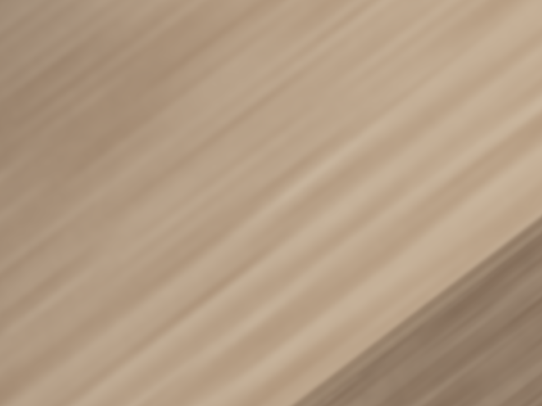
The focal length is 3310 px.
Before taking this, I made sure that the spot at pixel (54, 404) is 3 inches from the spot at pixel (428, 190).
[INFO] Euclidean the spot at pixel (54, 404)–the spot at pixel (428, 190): 3 inches
